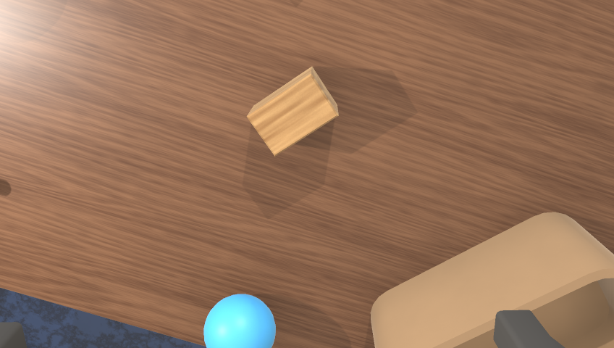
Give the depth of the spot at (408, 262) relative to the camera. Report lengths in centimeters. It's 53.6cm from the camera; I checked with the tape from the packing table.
From what you told me, 53.6 cm.
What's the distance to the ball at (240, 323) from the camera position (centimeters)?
49.3 cm from the camera.
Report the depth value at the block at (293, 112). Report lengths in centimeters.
The depth is 43.5 cm.
